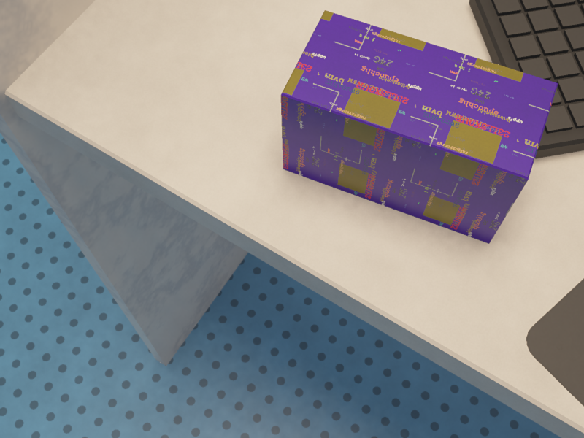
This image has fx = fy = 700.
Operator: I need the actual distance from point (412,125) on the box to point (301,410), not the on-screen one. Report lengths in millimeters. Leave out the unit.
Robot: 764
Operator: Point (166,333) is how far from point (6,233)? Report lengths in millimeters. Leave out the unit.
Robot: 375
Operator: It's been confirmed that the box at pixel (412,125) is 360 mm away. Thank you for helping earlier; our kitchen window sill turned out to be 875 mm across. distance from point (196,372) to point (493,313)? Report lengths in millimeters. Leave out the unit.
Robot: 755
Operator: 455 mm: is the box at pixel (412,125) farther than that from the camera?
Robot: Nope
